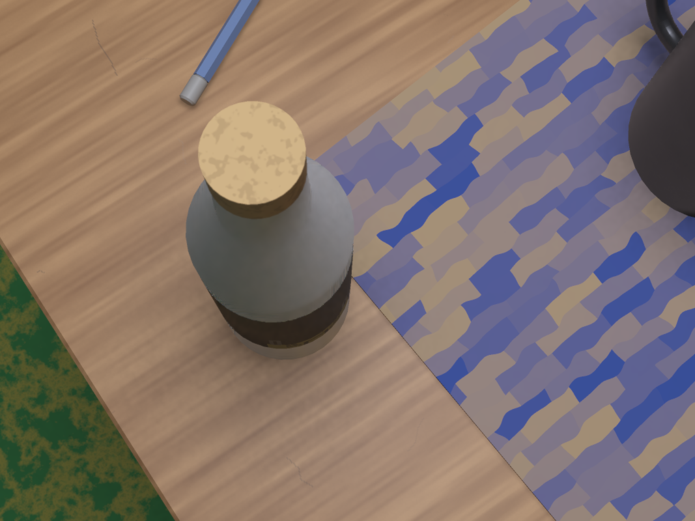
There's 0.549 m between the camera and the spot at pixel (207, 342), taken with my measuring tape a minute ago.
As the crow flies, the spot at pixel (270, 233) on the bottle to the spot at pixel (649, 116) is 0.241 m.
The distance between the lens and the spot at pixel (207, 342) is 0.549 m.
